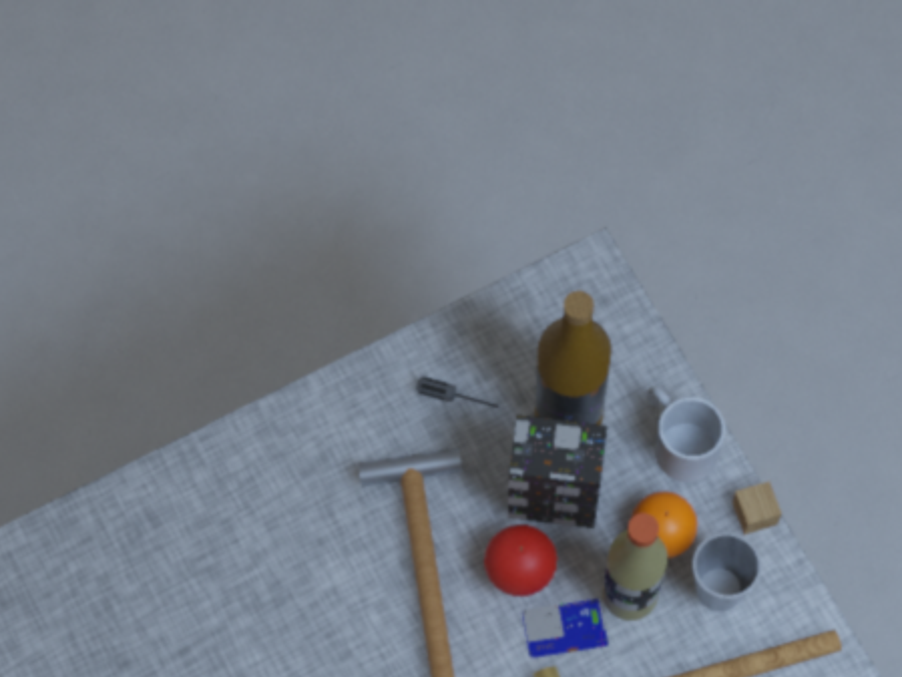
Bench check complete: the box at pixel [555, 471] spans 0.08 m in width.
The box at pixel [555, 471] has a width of 0.08 m.
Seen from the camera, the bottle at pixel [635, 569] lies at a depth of 2.05 m.
